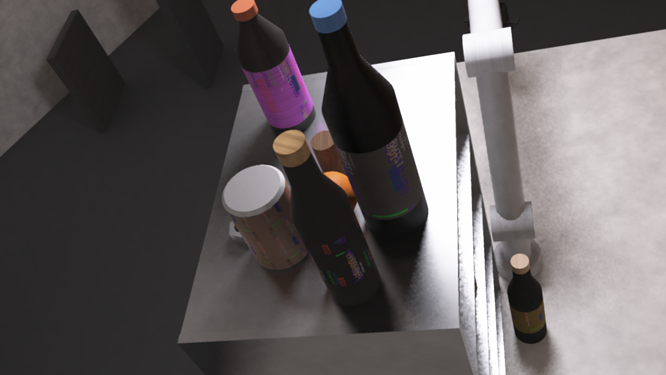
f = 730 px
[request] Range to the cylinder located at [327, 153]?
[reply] 0.88 m
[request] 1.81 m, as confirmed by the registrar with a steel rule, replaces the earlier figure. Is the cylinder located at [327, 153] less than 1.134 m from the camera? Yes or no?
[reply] No
